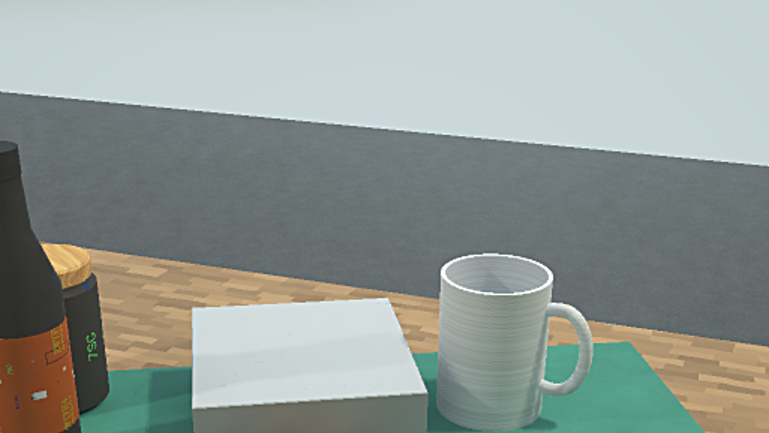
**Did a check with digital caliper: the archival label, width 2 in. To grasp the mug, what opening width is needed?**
The mug measures 4 in across.

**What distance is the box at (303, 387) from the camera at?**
The camera sees the box at (303, 387) at a depth of 29 in.

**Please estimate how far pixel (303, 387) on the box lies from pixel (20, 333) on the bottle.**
From pixel (303, 387) on the box to pixel (20, 333) on the bottle it is 8 in.

